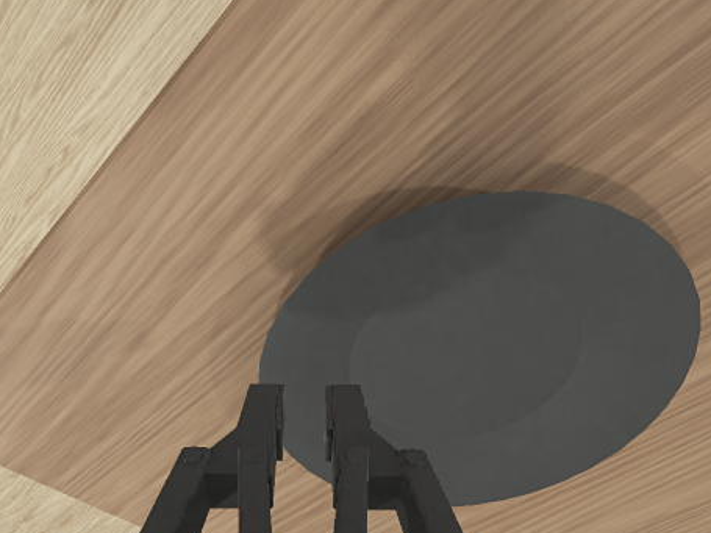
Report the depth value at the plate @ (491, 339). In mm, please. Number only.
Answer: 217
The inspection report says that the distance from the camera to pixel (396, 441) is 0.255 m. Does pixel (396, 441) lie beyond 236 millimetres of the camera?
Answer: Yes.
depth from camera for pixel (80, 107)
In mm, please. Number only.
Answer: 1017
